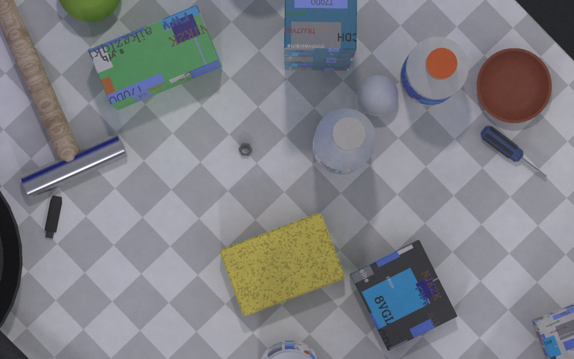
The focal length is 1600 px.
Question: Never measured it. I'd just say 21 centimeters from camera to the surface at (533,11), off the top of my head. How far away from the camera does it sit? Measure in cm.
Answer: 260 cm

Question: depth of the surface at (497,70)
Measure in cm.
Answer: 169 cm

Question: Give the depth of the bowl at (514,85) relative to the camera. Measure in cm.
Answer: 169 cm

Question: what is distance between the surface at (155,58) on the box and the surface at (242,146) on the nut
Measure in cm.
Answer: 14 cm

